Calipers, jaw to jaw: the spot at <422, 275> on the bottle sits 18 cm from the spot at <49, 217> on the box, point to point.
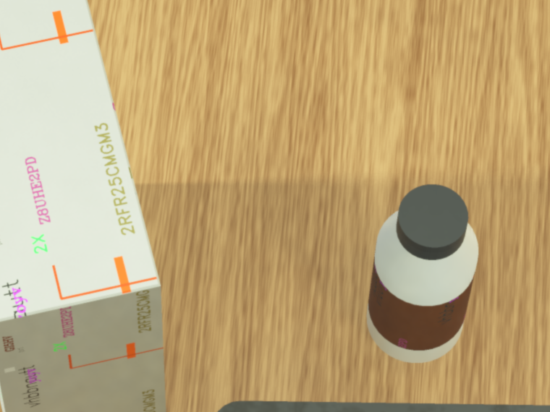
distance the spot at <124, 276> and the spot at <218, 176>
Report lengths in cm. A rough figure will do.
23 cm
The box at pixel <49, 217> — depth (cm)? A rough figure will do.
90 cm
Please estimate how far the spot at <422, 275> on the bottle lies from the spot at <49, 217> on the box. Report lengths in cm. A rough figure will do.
18 cm
